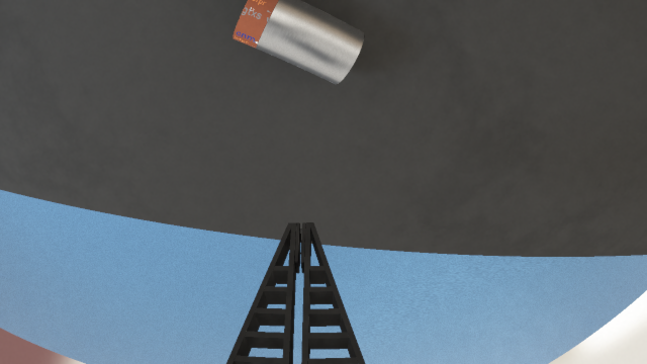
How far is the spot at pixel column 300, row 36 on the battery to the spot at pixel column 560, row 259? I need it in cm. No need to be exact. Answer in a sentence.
It comes to 211 centimetres.
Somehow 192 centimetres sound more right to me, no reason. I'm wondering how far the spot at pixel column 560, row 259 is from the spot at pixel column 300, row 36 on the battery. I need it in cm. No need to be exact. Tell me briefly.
approx 211 centimetres
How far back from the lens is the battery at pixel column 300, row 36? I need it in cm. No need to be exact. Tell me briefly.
Roughly 14 centimetres from the viewpoint.
